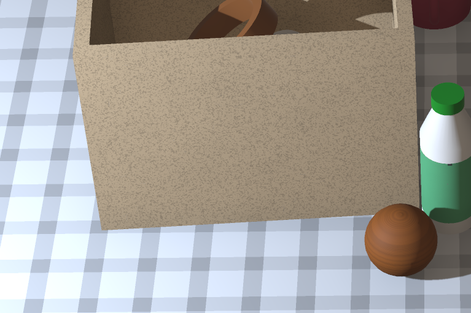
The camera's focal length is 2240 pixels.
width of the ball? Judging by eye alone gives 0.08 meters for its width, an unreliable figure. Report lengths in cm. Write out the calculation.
Depth ≈ 202.6 cm
Endpoints: (368, 256), (433, 224)
Apparent size = √((433 − 368)² + (256 − 224)²) = 72 px
Physical size = depth × apparent size ÷ focal length = 202.6 × 72 ÷ 2240 = 6.5 cm
